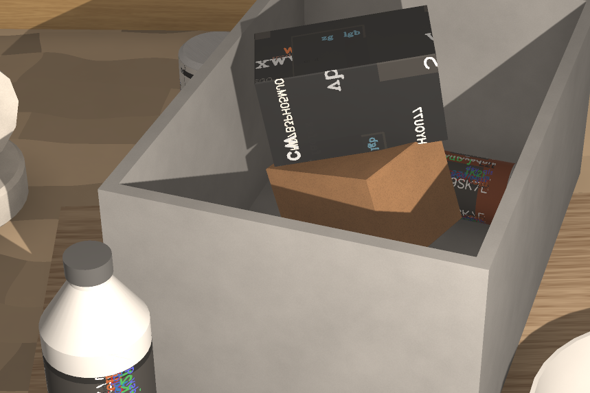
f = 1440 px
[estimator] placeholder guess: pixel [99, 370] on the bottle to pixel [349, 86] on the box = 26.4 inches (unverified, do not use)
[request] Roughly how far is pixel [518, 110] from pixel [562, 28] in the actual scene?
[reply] ~3.5 inches
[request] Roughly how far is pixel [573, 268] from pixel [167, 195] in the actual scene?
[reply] ~14.7 inches
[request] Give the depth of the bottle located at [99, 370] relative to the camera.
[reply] ~34.9 inches
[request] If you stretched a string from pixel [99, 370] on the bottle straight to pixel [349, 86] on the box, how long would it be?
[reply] ~11.3 inches
